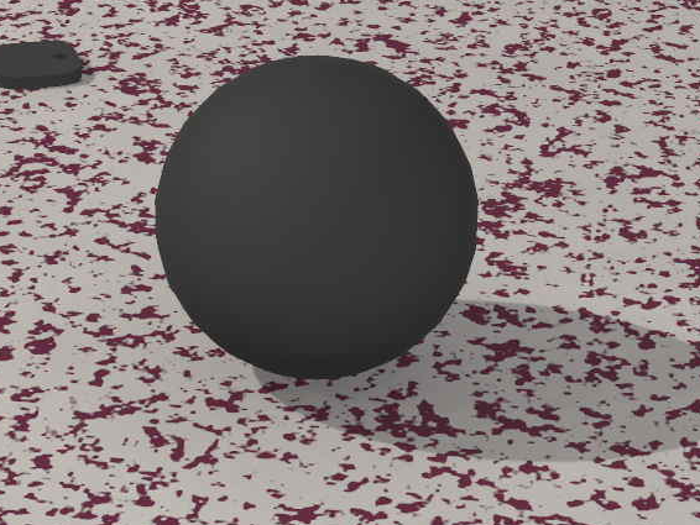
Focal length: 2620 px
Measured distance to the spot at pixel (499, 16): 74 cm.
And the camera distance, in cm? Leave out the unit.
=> 74
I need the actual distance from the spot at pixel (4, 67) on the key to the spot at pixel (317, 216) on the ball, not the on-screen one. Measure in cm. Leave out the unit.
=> 20.4
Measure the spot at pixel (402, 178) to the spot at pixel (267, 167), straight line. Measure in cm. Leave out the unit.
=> 2.7
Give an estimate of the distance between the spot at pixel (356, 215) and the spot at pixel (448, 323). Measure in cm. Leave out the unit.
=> 7
